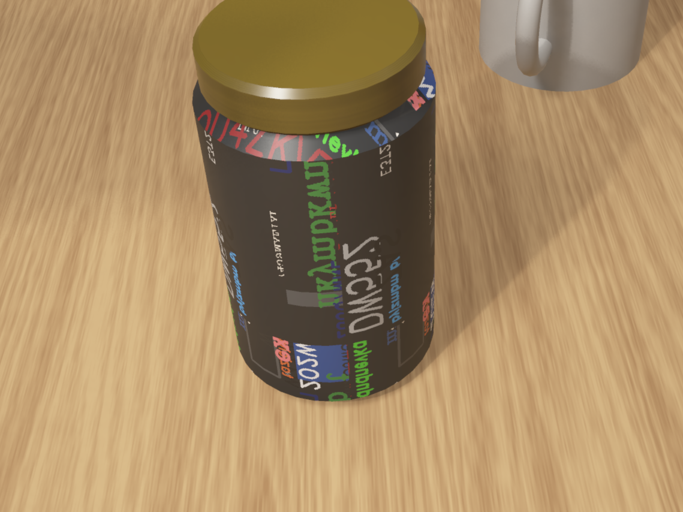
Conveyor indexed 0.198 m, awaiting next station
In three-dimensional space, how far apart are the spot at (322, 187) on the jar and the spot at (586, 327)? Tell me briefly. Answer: Around 0.138 m.
